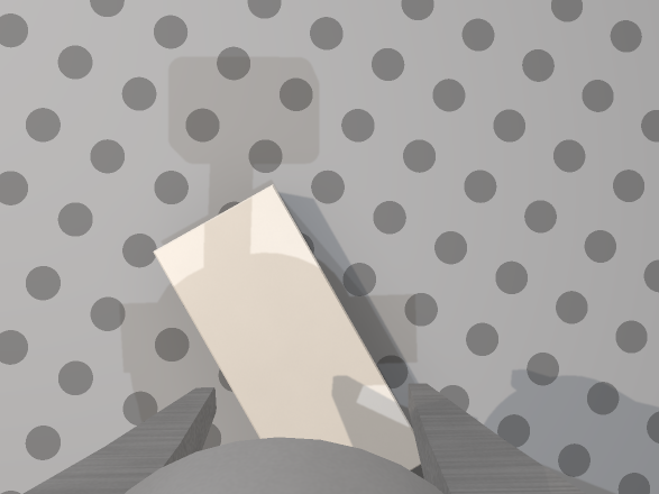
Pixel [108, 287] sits 0.286 metres from the camera.
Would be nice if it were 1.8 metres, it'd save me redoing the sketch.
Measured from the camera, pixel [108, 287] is 0.286 metres away.
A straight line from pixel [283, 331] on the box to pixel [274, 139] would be 0.103 metres long.
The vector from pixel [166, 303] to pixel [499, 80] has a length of 0.214 metres.
